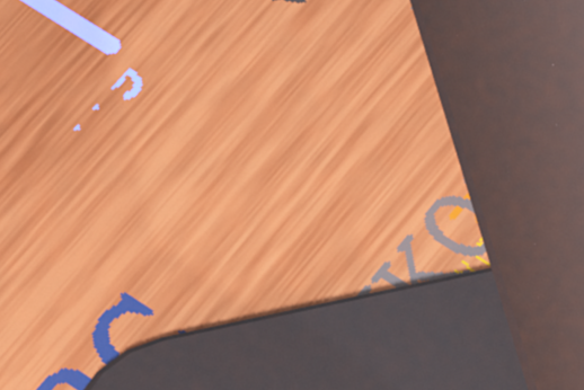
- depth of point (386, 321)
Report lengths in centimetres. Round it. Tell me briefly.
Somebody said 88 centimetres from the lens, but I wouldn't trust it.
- Around 69 centimetres.
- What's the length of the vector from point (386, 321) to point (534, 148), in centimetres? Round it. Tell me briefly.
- Around 17 centimetres.
